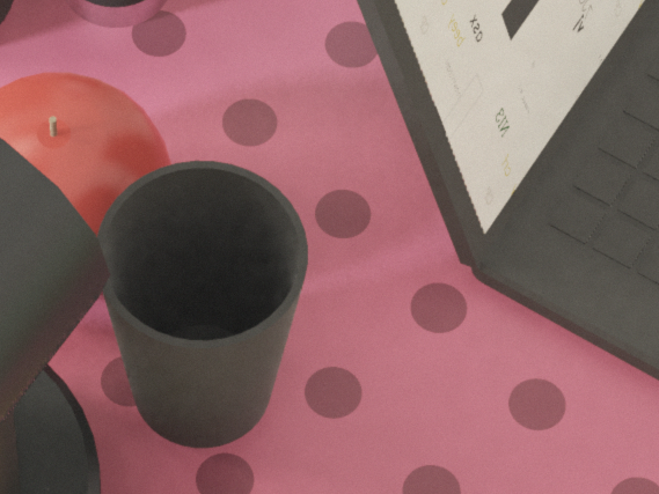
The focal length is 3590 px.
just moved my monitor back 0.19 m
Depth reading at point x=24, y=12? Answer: around 1.38 m
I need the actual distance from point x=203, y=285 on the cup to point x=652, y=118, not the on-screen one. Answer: around 0.19 m
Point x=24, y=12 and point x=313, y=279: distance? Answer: around 0.16 m
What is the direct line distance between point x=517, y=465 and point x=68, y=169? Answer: around 0.19 m
